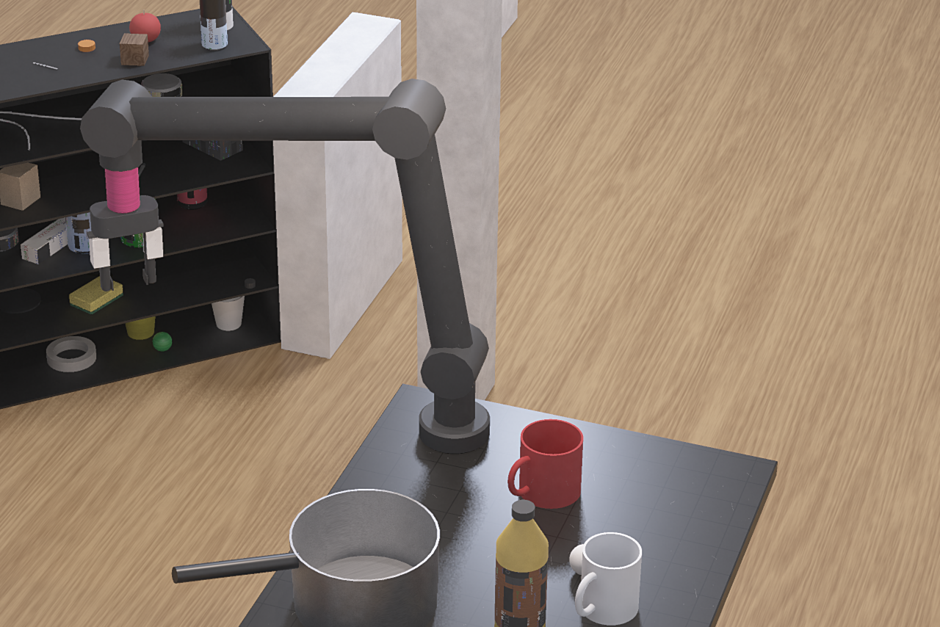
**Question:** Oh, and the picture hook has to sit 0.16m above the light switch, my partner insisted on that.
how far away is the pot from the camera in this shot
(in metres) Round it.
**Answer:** 3.2m, roughly.

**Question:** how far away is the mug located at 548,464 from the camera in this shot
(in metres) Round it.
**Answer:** 3.3m.

